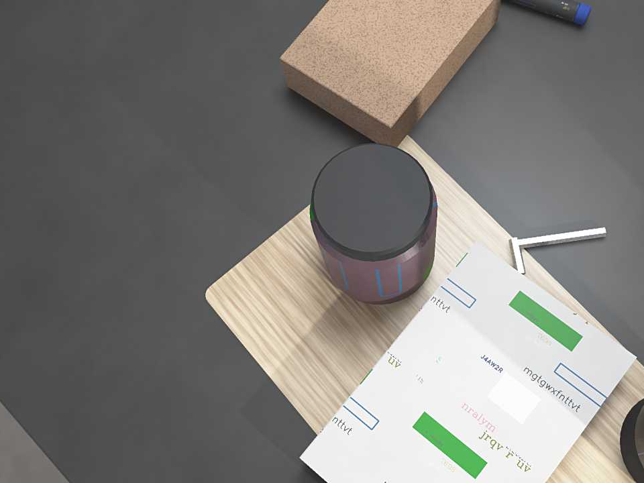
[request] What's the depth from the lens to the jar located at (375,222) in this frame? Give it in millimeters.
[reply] 486
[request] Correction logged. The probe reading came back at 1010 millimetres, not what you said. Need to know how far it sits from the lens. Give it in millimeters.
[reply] 1010
